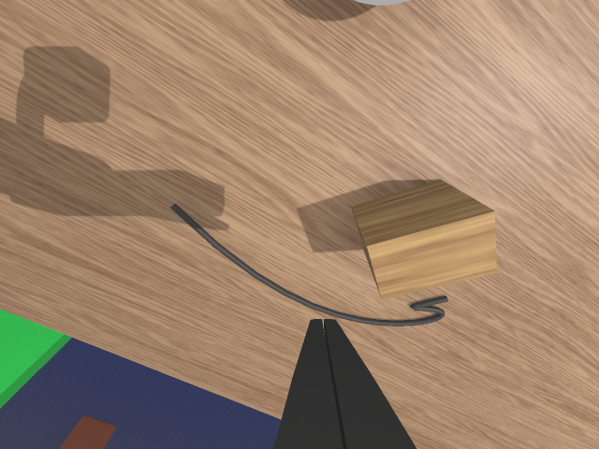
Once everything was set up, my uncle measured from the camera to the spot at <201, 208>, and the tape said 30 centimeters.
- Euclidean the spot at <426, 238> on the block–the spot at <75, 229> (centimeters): 40.2
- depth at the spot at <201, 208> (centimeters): 30
